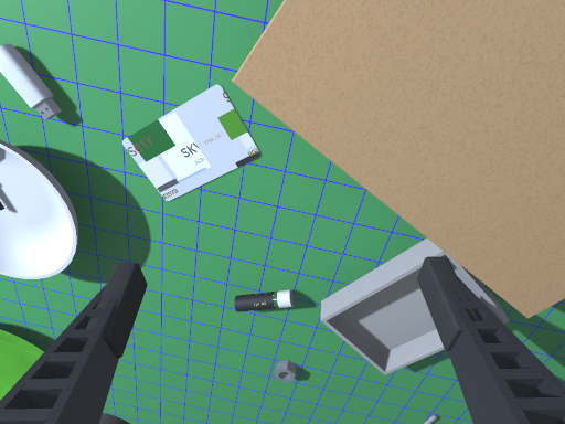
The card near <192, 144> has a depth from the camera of 238 mm.
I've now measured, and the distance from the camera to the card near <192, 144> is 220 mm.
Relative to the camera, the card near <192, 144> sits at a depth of 220 mm.
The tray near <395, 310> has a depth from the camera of 269 mm.
